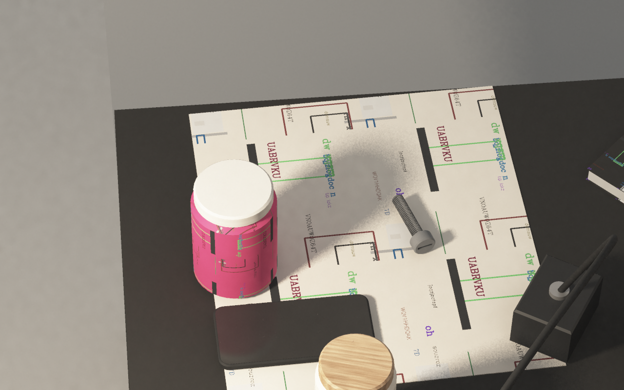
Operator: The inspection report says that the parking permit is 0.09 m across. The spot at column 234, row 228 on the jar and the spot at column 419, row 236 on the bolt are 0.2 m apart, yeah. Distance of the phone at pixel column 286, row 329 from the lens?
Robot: The camera is 2.05 m from the phone at pixel column 286, row 329.
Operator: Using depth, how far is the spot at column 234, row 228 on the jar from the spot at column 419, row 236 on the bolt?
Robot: I get 0.2 m.
